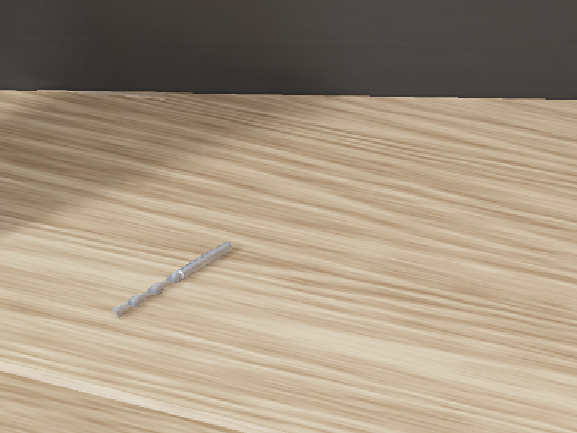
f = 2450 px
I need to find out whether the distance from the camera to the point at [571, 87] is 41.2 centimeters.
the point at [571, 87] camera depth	84.3 centimeters
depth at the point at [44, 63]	83.6 centimeters
